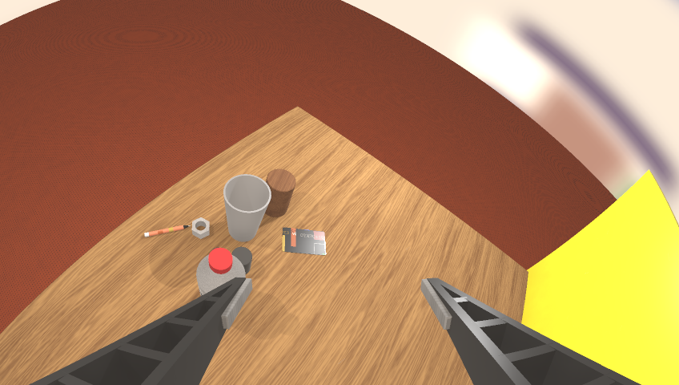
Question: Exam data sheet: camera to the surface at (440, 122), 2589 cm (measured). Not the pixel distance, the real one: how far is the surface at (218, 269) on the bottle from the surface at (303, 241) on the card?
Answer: around 261 mm

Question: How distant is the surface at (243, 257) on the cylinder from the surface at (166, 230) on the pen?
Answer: around 161 mm

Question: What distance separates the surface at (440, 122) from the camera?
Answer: That 2589 cm doesn't fit this picture. I'd estimate 2589 mm.

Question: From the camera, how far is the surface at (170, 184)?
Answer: around 1324 mm

